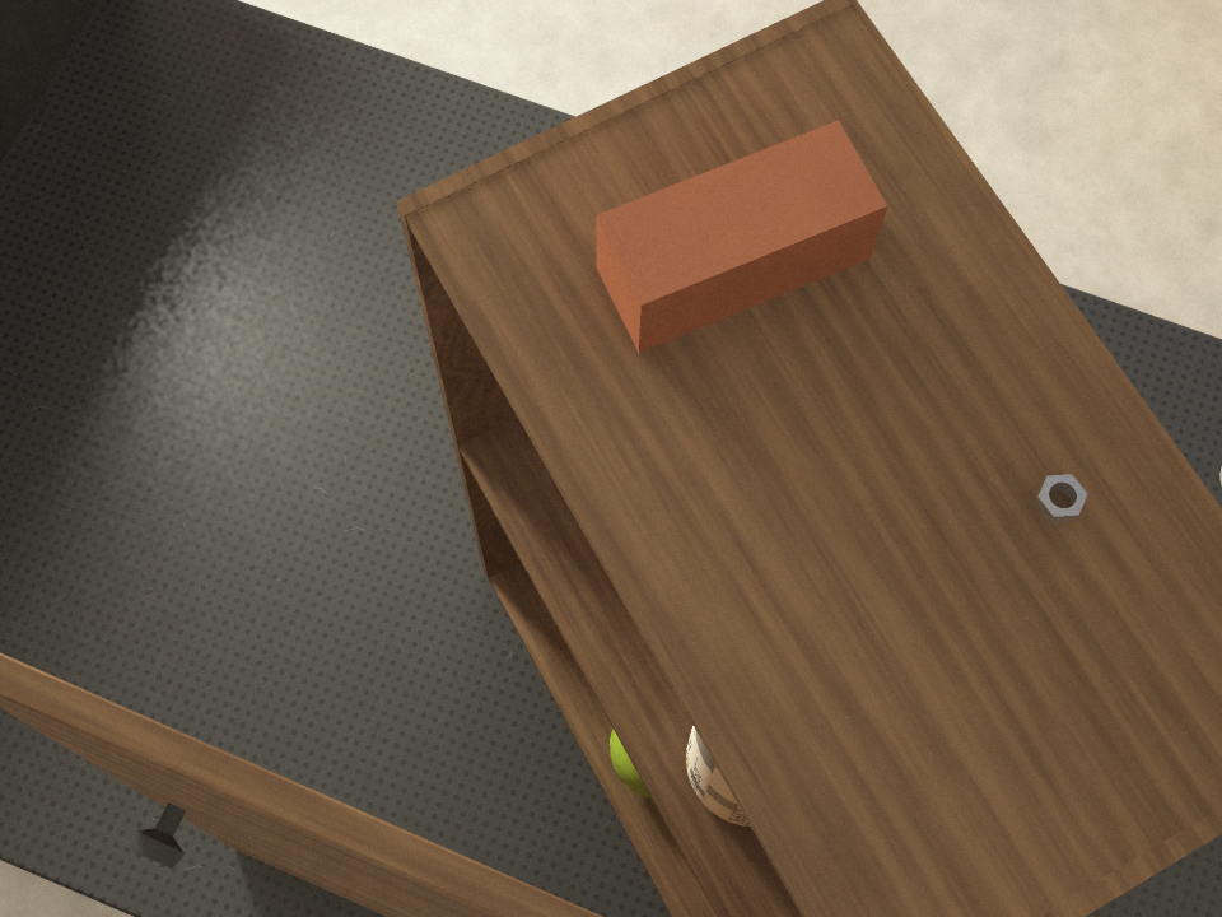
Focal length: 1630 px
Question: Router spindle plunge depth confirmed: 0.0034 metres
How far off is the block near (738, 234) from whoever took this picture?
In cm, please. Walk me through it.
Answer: True size: about 10.7 cm
Opposite edges: (607, 288), (873, 180)
Apparent size = sqrt((873 - 607)^2 + (288 - 180)^2) = 287 px
Depth = focal length * true size / apparent size = 1630 * 10.7 / 287 = 60.8 cm
